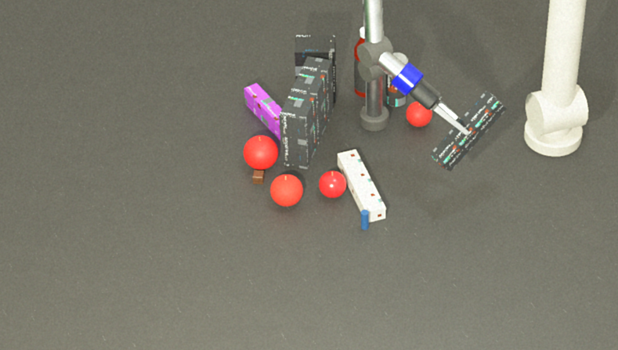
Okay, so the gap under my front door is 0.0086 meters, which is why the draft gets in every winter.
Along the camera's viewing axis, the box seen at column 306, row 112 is 2.76 meters out.
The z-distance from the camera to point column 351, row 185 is 2.77 meters.
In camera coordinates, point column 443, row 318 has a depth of 2.51 meters.
